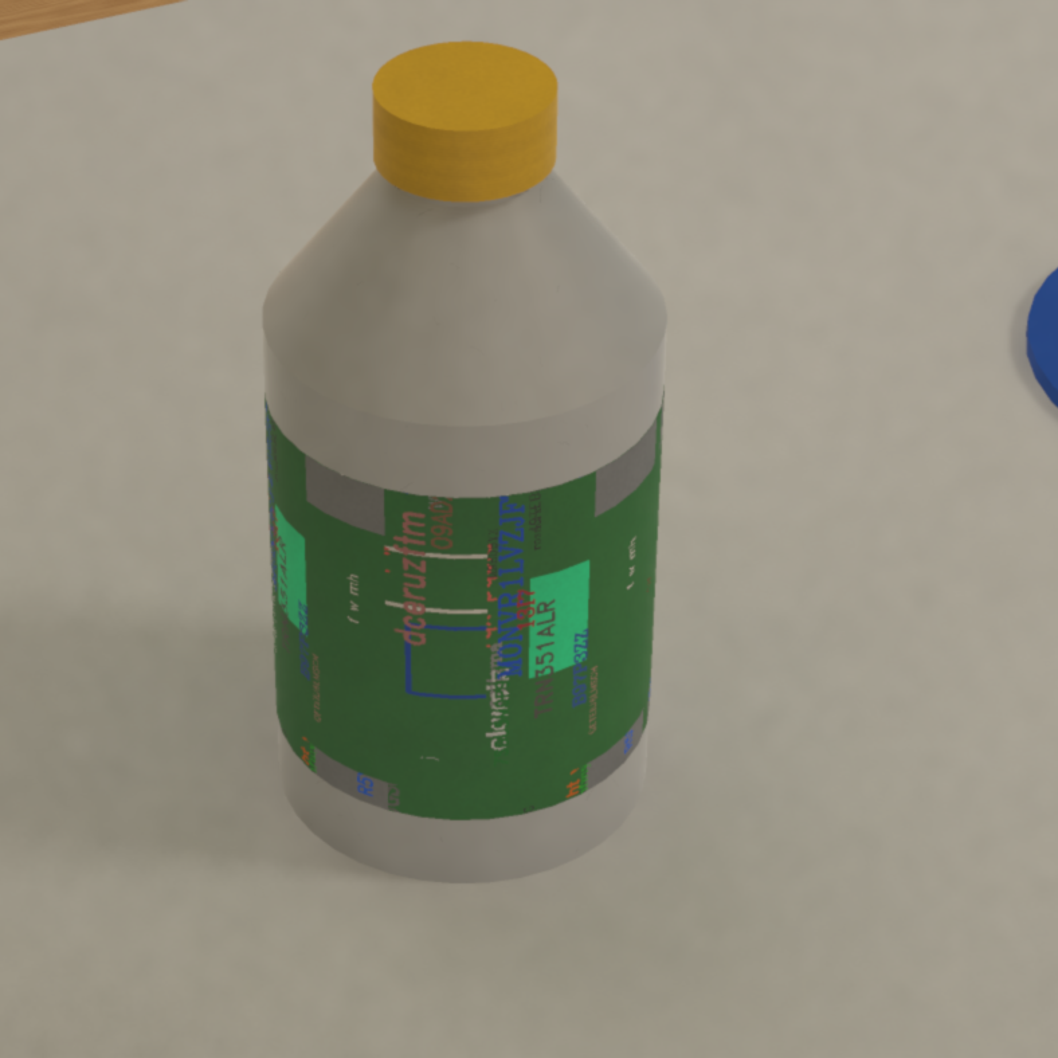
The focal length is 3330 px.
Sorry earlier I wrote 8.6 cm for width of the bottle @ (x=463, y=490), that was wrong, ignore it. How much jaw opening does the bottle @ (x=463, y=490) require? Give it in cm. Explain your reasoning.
Distance from the camera ≈ 56.4 cm
Edges: (267, 462), (659, 462)
Apparent size = 659 - 267 = 392 px
Actual size = distance from the camera * apparent size / focal length = 56.4 * 392 / 3330 = 6.6 cm
